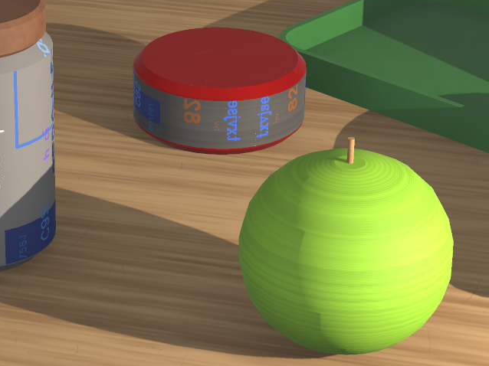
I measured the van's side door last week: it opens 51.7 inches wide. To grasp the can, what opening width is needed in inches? around 3.3 inches
